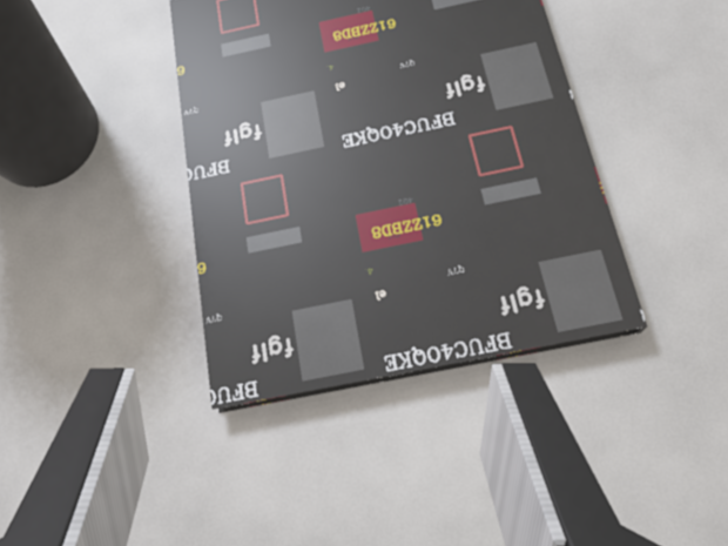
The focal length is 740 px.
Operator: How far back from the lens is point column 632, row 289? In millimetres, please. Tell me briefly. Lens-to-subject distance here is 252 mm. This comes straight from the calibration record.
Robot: That's 252 mm.
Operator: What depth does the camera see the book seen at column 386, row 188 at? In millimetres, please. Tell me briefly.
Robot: 273 mm from the camera.
